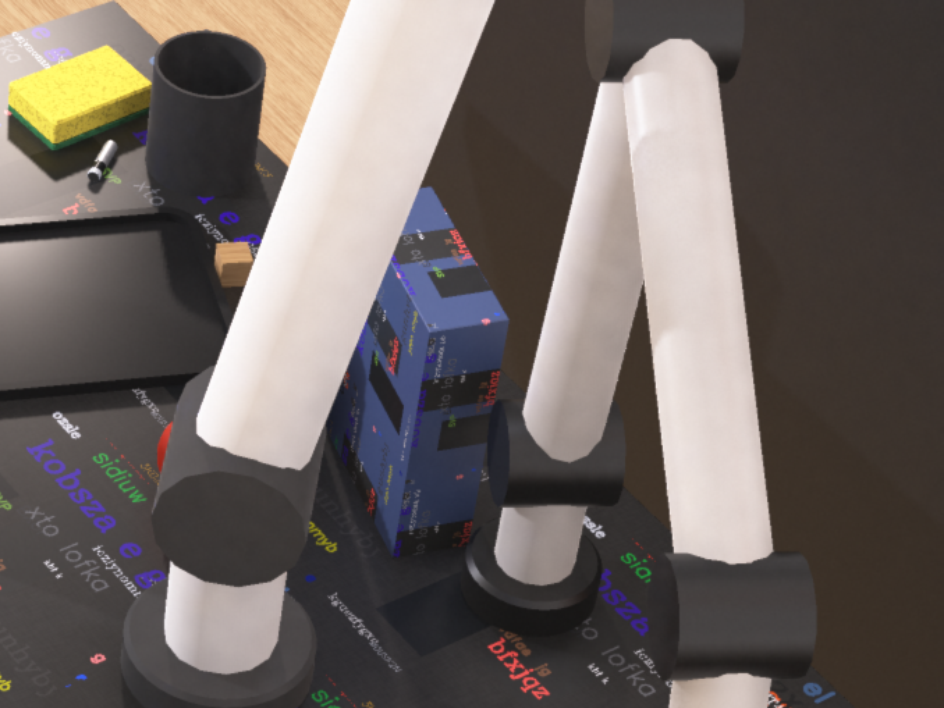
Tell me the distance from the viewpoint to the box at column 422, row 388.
2.57 m
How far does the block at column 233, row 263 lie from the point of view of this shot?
2.87 m
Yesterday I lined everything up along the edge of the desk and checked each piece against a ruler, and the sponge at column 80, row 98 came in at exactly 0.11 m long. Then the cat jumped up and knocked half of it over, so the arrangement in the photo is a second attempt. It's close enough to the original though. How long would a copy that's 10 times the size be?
1.1 m
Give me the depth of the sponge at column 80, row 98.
3.12 m
